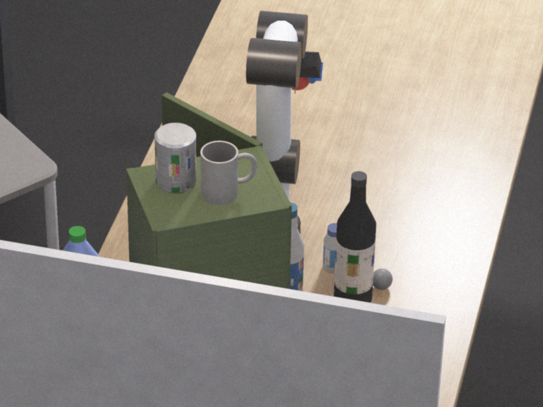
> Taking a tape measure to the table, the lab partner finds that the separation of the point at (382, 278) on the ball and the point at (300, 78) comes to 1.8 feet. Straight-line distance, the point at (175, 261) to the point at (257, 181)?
0.7 feet
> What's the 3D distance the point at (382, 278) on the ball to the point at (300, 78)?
1.8 feet
